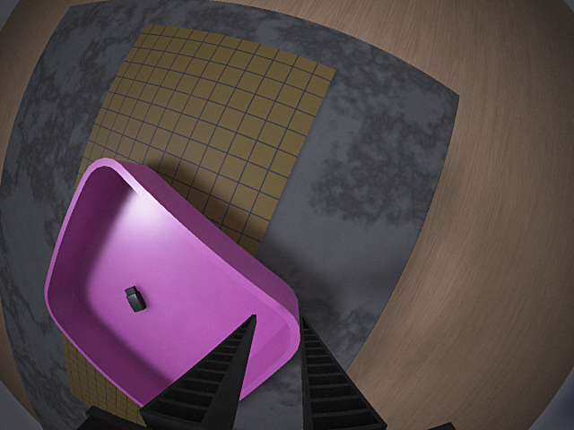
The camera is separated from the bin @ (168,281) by 214 mm.
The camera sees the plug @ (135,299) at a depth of 208 mm.
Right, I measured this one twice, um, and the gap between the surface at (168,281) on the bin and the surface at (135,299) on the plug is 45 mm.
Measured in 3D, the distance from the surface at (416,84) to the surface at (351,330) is 259 mm.
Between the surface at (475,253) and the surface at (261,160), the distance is 1299 mm.
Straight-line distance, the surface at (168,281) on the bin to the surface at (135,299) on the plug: 45 mm.
